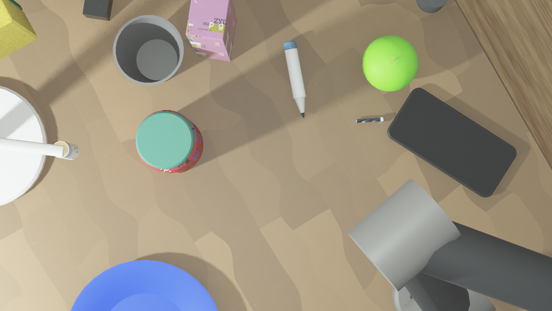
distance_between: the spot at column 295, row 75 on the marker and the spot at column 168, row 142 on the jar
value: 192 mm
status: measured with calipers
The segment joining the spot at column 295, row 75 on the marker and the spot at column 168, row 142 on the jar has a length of 192 mm.
